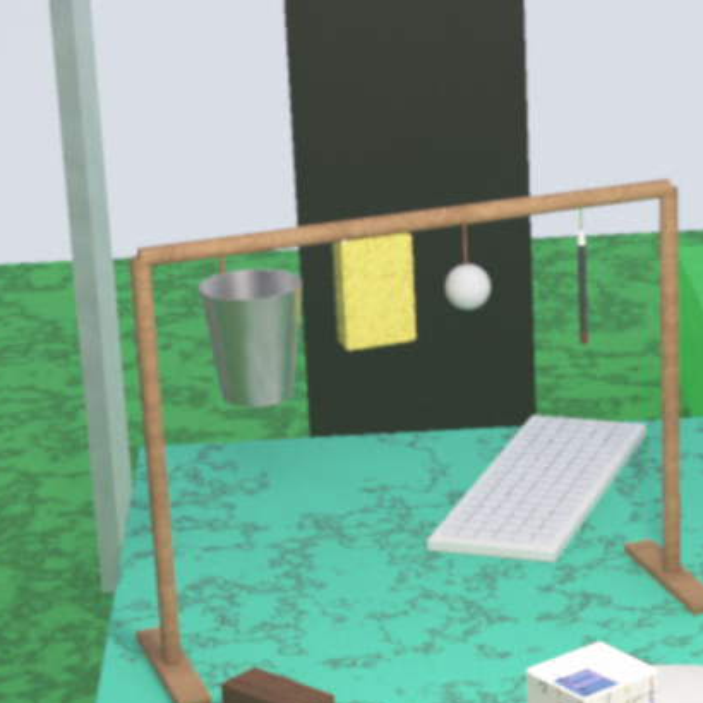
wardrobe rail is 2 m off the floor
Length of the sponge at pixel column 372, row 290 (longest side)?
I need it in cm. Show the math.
Depth: about 229.3 cm
Endpoints: (370, 237), (376, 345)
Size in the image = sqrt((376 - 370)^2 + (345 - 237)^2) = 108 px
Focal length: about 2630 px
Actual size = depth * size in the image / focal length = 229.3 * 108 / 2630 = 9.4 cm
